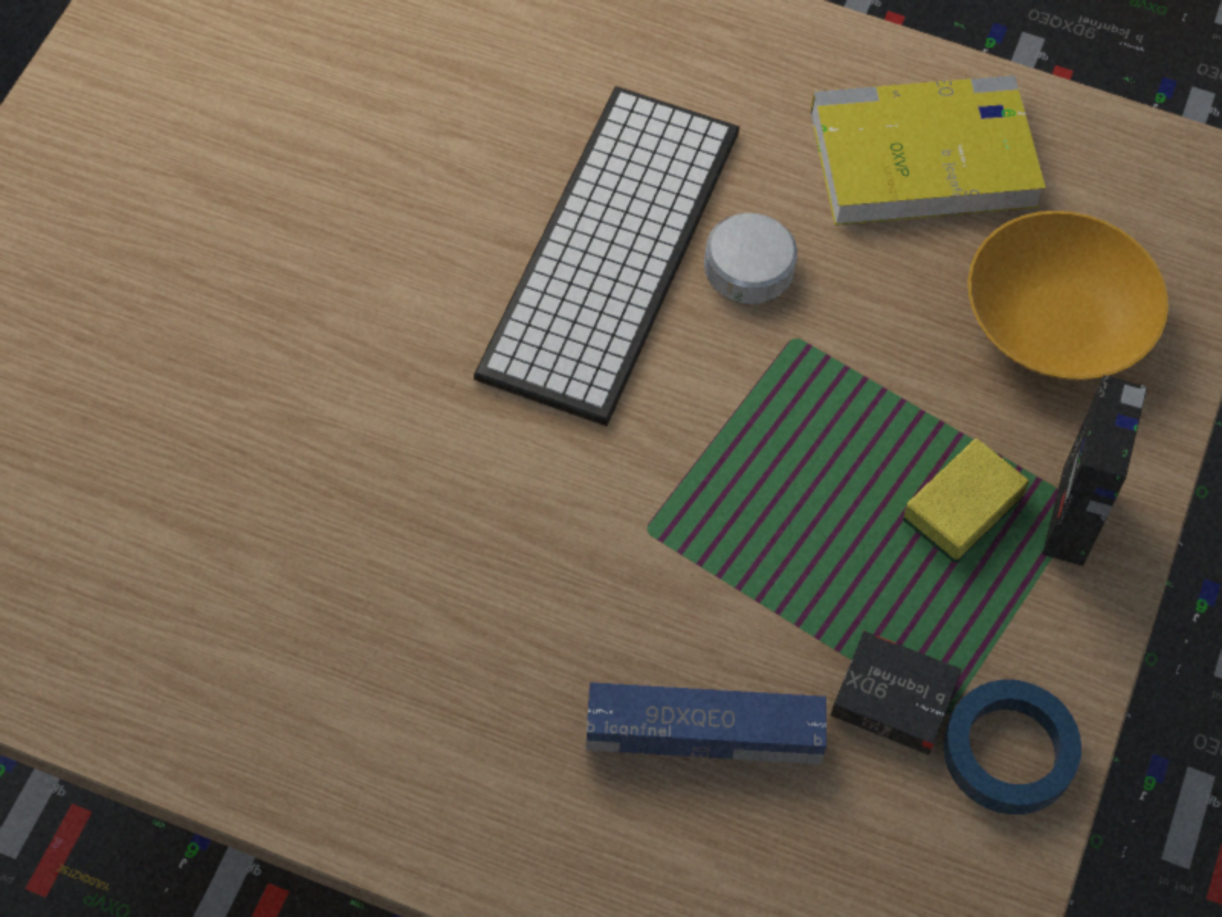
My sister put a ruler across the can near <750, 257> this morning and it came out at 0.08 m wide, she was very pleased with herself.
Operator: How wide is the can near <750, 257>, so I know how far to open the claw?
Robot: 0.08 m.
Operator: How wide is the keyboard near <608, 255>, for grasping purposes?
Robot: Approximately 0.12 m.
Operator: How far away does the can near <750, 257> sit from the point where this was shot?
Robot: Approximately 1.95 m.
